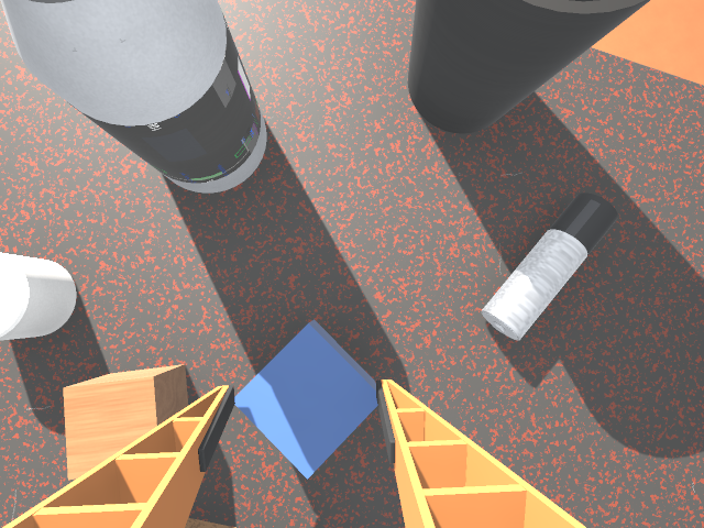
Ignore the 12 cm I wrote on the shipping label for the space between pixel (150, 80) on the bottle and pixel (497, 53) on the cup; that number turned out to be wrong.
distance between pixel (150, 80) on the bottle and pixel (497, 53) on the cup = 9 cm.
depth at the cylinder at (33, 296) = 15 cm.
